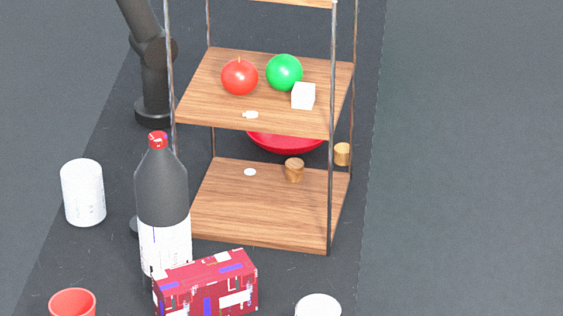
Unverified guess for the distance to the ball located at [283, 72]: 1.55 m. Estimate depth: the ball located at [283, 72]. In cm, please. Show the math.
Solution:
True size ≈ 6.5 cm
Opposite edges: (270, 84), (297, 59)
Size in pixels = sqrt((297 - 270)^2 + (84 - 59)^2) = 37 px
Focal length ≈ 1220 px
Distance from the camera = focal length * true size / size in pixels = 1220 * 6.5 / 37 = 214.3 cm
